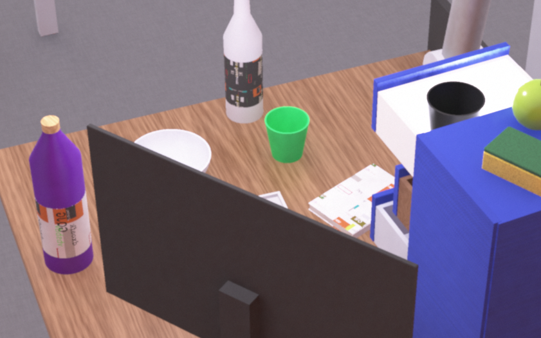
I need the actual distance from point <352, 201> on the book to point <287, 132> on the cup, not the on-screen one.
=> around 0.19 metres
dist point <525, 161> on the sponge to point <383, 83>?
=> around 0.32 metres
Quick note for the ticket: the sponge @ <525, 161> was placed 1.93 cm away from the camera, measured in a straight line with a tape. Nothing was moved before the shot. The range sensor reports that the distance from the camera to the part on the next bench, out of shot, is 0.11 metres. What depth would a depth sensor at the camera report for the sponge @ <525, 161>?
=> It looks closer to 1.93 metres, so I'd double-check that 1.93 cm.
